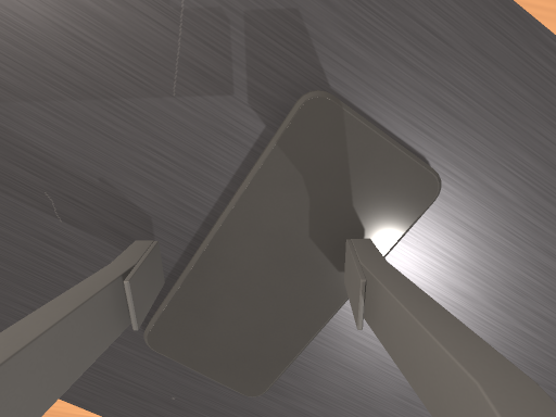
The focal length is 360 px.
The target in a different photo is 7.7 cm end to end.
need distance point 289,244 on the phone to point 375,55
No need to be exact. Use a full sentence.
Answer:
The direct distance between point 289,244 on the phone and point 375,55 works out to 8 cm.
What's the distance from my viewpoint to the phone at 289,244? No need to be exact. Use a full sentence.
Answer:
Seen from the camera, the phone at 289,244 lies at a depth of 16 cm.
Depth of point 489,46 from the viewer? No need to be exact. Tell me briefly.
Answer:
The distance between the lens and point 489,46 is 14 cm.
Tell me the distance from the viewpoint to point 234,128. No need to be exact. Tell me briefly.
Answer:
Measured from the camera, point 234,128 is 15 cm away.
